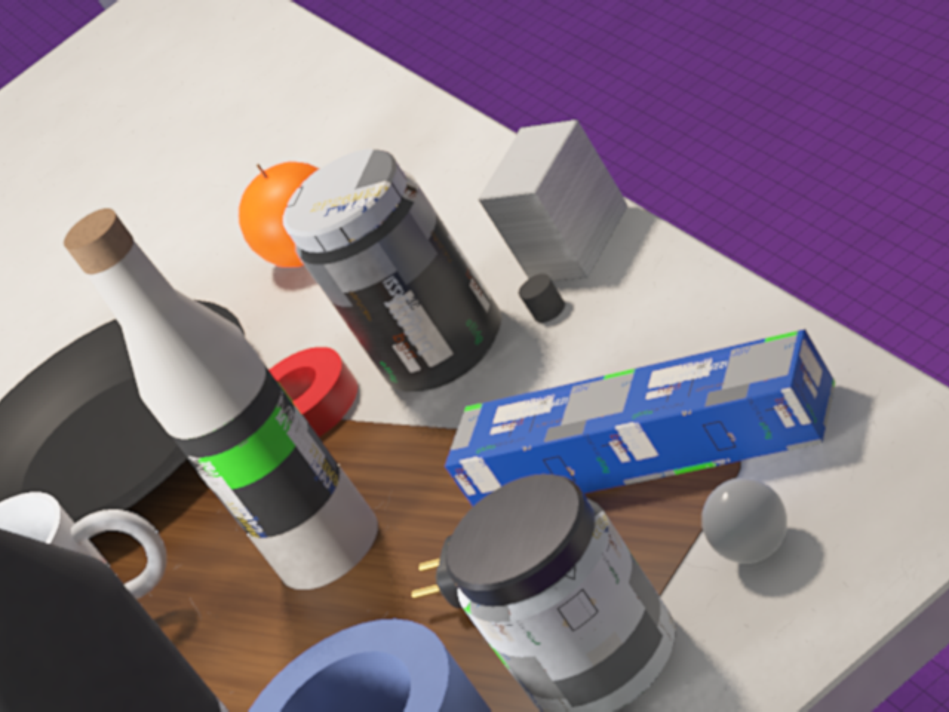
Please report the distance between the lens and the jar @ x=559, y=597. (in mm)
1150 millimetres.
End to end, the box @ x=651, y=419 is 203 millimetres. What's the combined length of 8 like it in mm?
1624 millimetres.
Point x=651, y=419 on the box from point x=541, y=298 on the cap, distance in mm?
192 millimetres.
